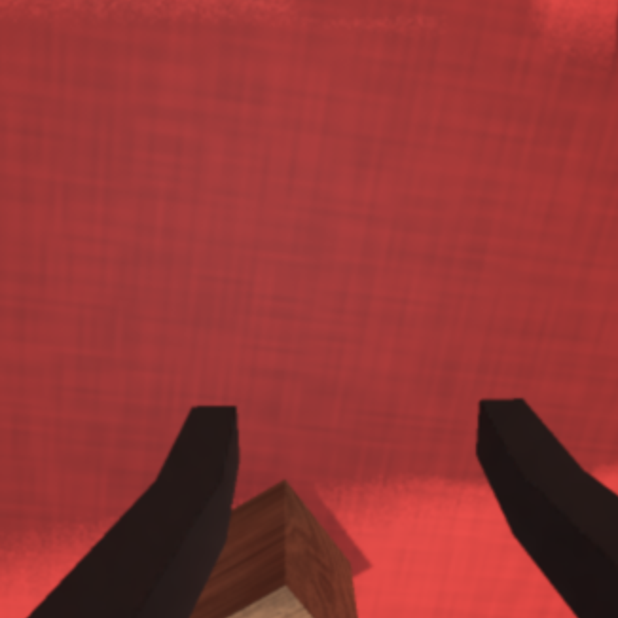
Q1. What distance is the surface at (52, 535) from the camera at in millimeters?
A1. 157 mm.

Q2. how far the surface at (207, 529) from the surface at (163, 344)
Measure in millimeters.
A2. 51 mm.

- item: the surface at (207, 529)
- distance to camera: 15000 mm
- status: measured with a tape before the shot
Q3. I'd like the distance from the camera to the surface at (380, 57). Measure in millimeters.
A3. 116 mm.

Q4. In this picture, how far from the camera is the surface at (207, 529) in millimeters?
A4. It looks closer to 98 mm, so I'd double-check that 15000 mm.

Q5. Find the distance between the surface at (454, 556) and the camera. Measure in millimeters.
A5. 166 mm.

